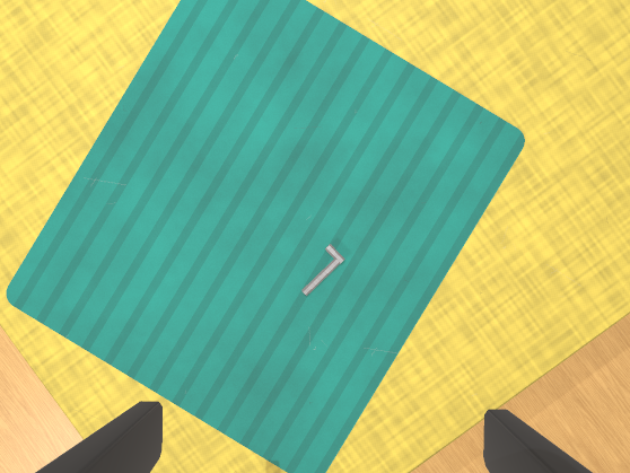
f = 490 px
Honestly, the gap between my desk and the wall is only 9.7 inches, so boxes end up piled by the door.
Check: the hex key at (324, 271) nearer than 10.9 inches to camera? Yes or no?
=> No.
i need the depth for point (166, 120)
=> 13.3 inches.
